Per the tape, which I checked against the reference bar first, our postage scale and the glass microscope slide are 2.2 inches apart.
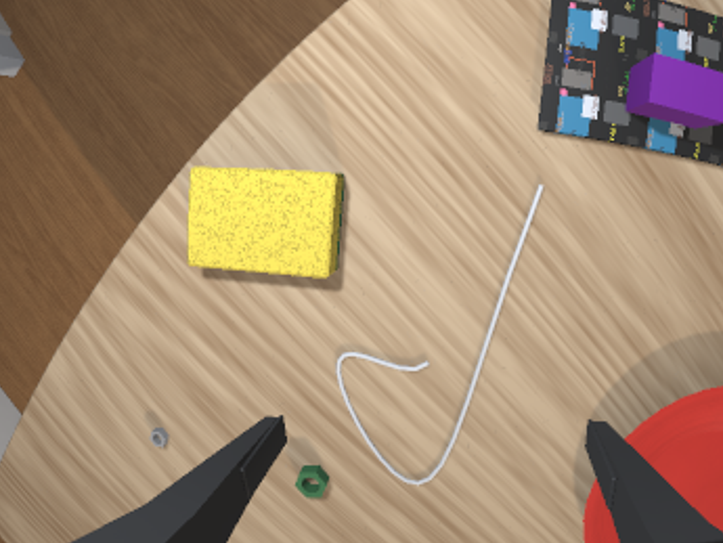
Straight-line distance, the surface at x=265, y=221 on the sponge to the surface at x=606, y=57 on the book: 10.7 inches.
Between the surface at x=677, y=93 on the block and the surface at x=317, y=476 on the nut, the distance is 15.9 inches.
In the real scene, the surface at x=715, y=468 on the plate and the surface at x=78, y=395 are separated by 24.4 inches, point to point.
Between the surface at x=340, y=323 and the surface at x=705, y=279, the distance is 11.6 inches.
